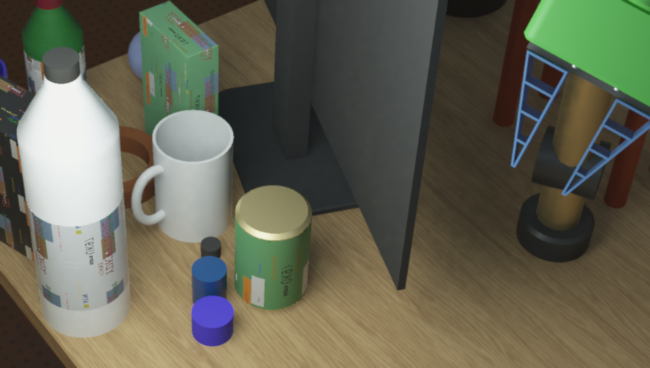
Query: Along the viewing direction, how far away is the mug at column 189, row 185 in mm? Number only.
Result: 1333
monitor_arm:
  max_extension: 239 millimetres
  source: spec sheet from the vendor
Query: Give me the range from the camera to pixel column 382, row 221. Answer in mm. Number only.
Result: 1251
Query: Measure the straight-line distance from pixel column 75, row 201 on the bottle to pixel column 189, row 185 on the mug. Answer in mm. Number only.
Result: 190
